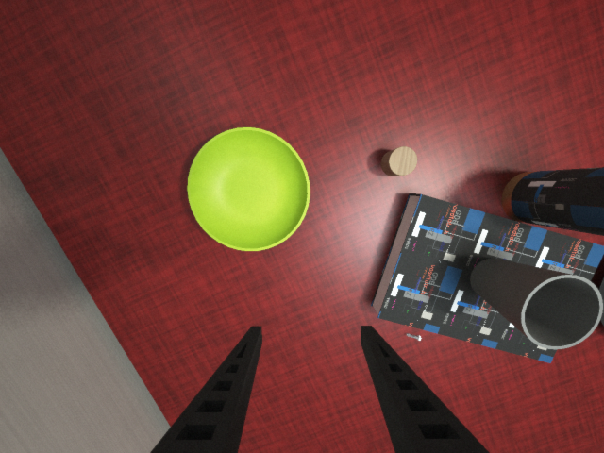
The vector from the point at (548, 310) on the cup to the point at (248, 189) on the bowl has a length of 35.9 cm.
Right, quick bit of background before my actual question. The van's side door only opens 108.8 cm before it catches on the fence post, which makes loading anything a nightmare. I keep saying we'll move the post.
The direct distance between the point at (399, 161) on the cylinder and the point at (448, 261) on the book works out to 13.7 cm.
